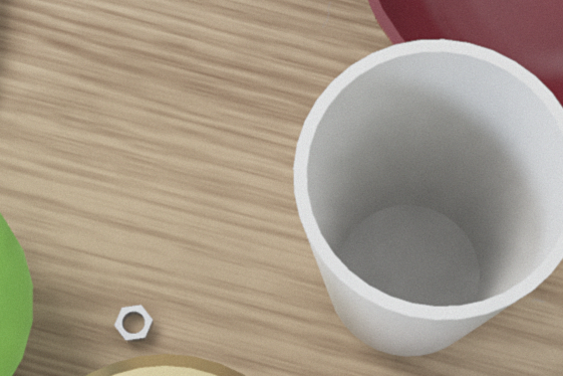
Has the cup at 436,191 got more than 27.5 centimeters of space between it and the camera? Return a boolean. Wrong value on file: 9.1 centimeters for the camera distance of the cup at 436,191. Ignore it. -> true
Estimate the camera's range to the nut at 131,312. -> about 45 centimeters
